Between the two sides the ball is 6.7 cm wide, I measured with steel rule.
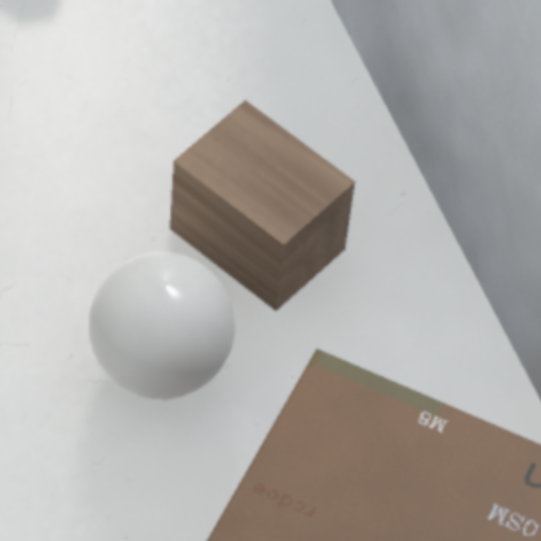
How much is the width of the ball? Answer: 6.7 cm
